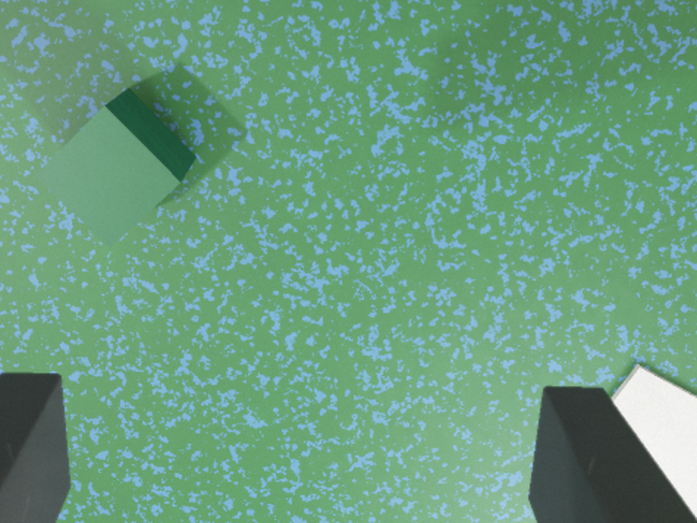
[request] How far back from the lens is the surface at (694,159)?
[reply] 252 mm
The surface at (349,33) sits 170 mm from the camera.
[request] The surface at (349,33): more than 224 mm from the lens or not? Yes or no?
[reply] no
